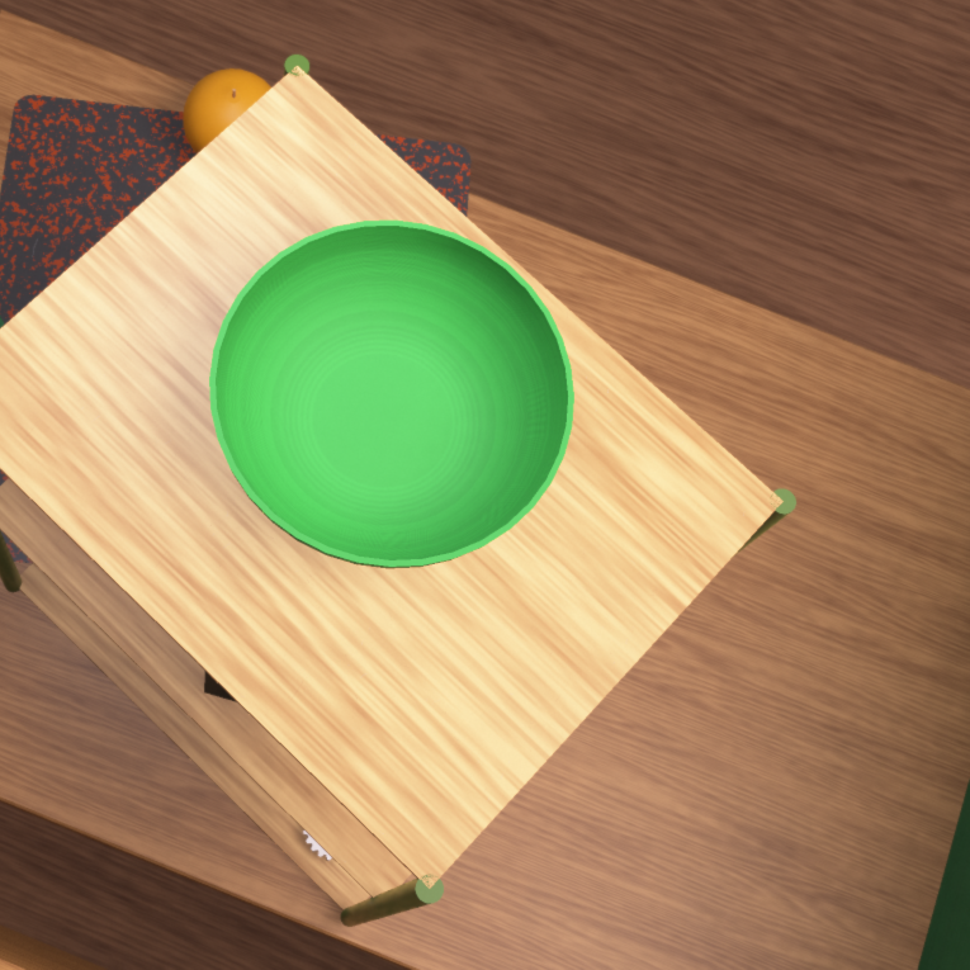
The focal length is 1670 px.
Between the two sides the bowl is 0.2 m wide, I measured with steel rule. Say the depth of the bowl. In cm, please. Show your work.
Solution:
Physical span ≈ 20.0 cm (from the question)
Opposite edges: (232, 472), (549, 314)
Span in pixels = √((549 - 232)² + (472 - 314)²) = 354 px
Depth = focal length · physical span / span in pixels = 1670 · 20.0 / 354 = 94.4 cm
